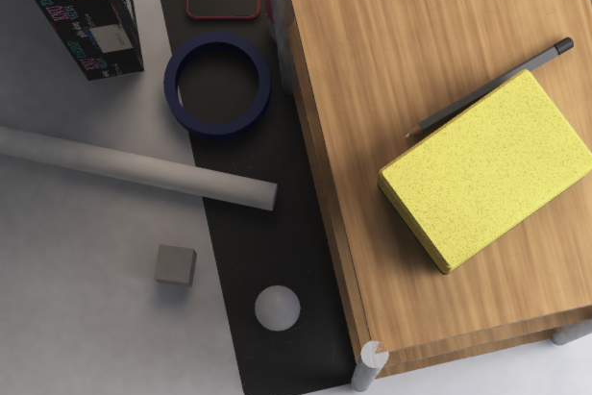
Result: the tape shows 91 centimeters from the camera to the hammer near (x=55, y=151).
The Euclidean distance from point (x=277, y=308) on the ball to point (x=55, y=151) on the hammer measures 18.9 centimeters.
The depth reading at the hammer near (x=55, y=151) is 91 centimeters.
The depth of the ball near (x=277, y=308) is 87.5 centimeters.
